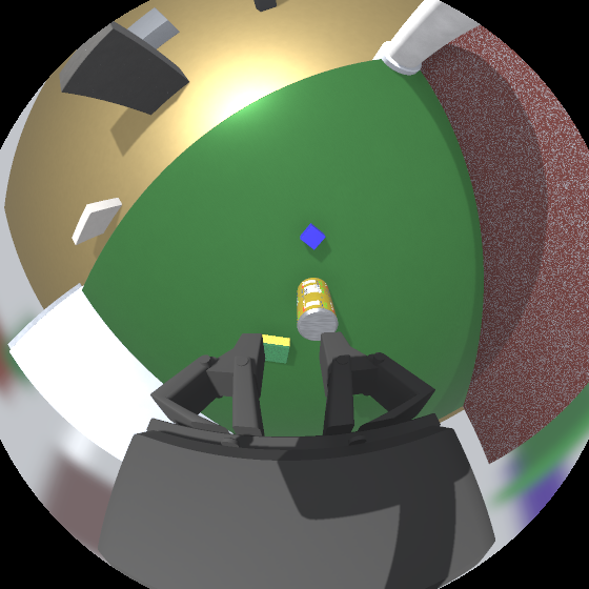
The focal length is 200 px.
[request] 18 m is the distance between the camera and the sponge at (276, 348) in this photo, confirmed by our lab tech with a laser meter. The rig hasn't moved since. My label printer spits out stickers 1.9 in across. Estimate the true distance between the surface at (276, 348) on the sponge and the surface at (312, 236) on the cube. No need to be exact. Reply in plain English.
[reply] 10 in
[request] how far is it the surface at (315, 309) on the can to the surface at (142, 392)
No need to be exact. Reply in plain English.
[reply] About 27 in.
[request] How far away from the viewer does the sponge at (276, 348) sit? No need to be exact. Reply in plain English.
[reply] That 18 m doesn't fit this picture. I'd estimate 18 in.
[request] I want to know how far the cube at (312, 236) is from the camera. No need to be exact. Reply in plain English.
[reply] Roughly 13 in from the viewpoint.
